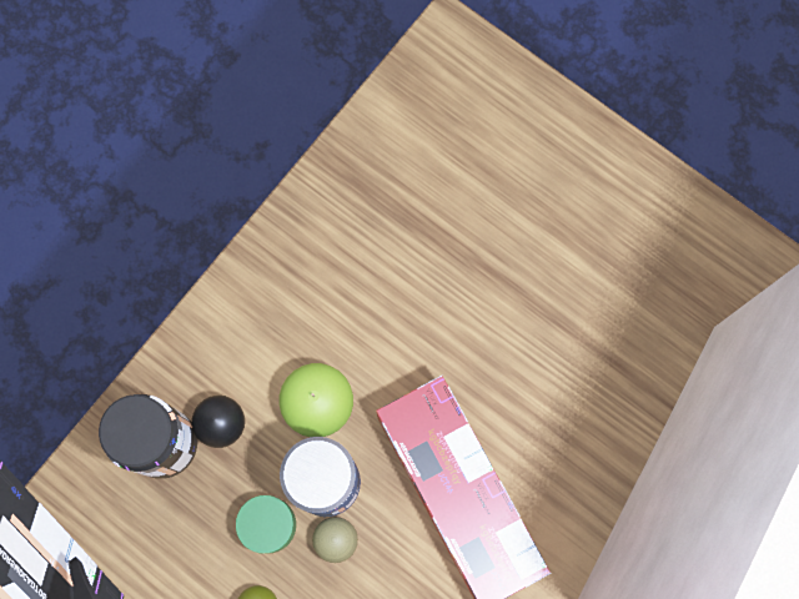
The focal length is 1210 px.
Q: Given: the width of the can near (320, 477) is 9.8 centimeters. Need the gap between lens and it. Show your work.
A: True span = 9.8 cm (from the question)
Opposite edges: (291, 448), (348, 505)
Span in pixels = sqrt((348 - 291)^2 + (505 - 448)^2) = 81 px
Distance = focal length * true span / span in pixels = 1210 * 9.8 / 81 = 146.4 cm
